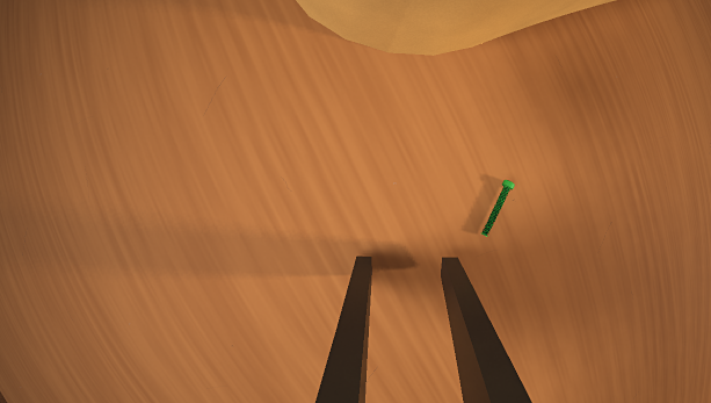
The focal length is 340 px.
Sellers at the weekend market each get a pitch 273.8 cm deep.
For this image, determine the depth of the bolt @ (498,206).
15.7 cm.
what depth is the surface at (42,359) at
15 cm.
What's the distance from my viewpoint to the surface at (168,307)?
15.4 cm.
